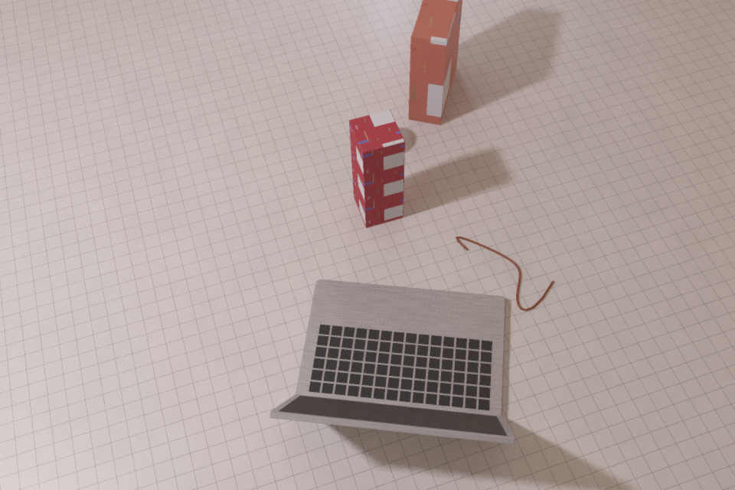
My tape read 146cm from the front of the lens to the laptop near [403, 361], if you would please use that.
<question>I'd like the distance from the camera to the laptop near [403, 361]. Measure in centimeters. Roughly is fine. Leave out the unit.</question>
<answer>146</answer>
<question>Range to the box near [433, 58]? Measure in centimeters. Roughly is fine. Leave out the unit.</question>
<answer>163</answer>
